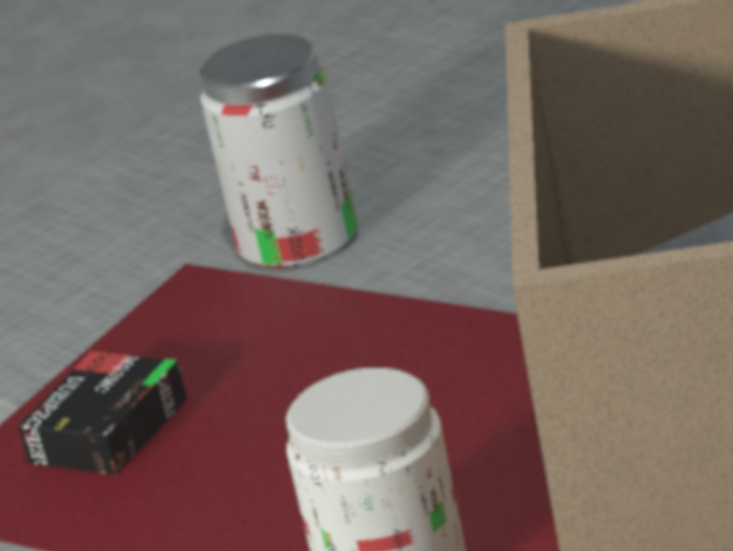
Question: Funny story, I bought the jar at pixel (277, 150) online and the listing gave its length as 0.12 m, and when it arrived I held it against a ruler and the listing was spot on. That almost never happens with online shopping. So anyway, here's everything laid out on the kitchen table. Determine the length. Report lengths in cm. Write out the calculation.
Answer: True size ≈ 12.0 cm (your figure)
There's nothing to calculate: the length is 12.0 cm.
